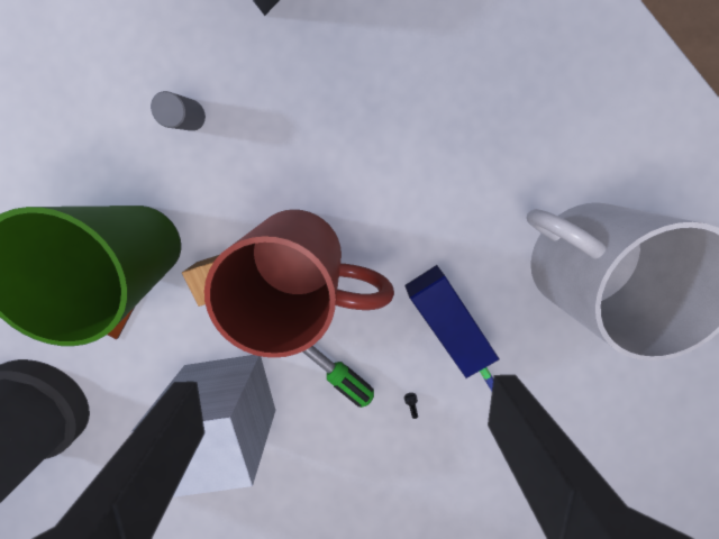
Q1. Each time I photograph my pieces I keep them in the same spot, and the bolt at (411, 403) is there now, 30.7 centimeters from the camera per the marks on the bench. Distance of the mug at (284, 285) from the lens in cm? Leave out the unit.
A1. 28.1

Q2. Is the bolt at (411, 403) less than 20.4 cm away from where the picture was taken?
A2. Nope.

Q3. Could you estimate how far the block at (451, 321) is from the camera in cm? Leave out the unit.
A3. 26.5

